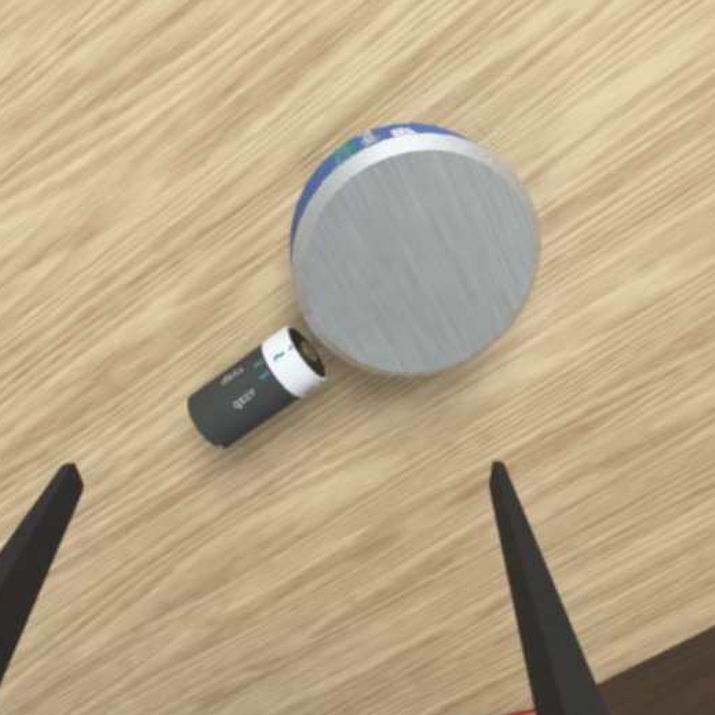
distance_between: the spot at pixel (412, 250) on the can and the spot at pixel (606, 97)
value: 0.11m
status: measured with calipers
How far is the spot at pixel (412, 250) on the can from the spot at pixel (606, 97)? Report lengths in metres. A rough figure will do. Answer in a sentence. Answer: Between the spot at pixel (412, 250) on the can and the spot at pixel (606, 97), the distance is 0.11m.
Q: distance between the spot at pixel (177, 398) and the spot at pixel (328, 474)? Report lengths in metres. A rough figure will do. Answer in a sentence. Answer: A string stretched from the spot at pixel (177, 398) to the spot at pixel (328, 474) would measure 0.09m.
